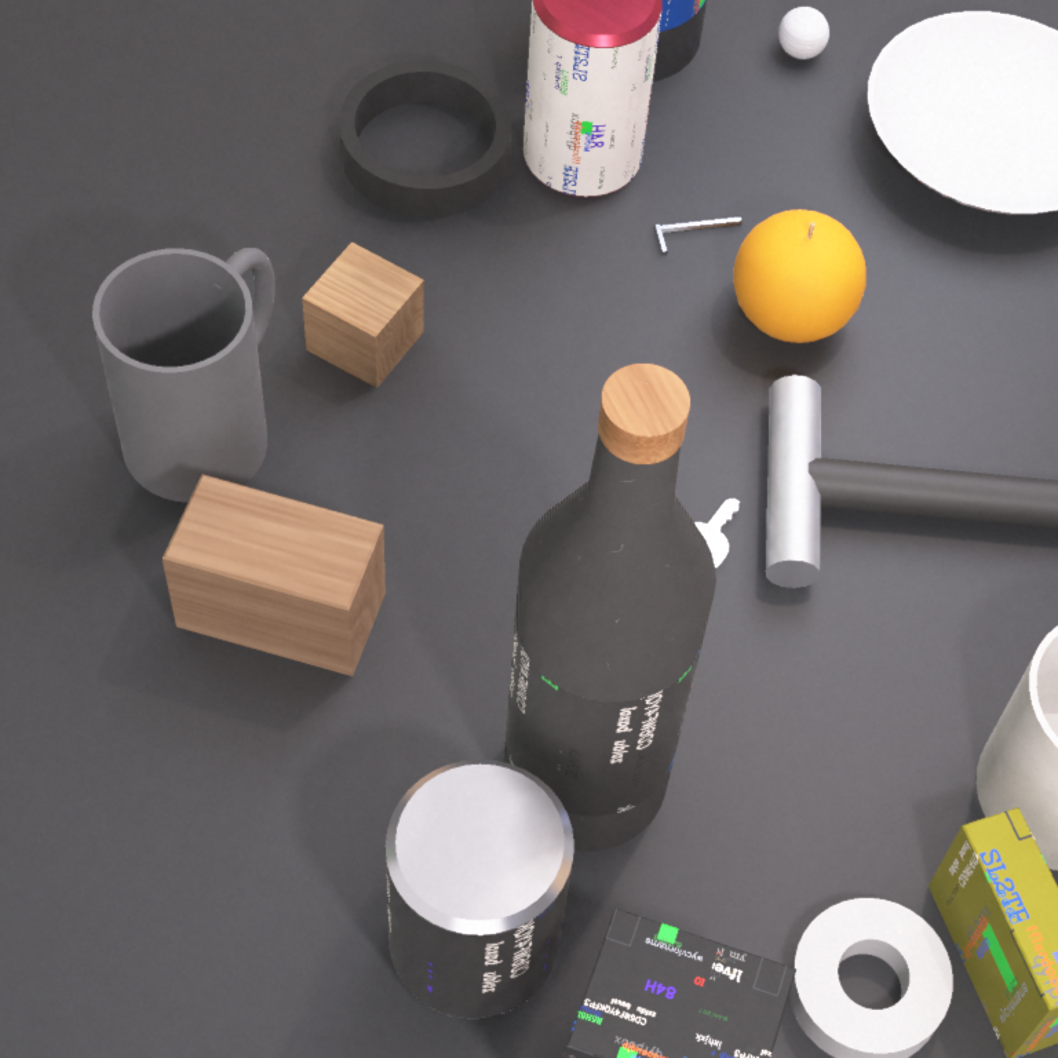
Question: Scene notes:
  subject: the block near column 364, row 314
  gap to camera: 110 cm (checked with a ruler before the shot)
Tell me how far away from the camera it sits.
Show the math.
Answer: Distance = 110.0 cm (your figure)
There's nothing to calculate: the depth is 110.0 cm.
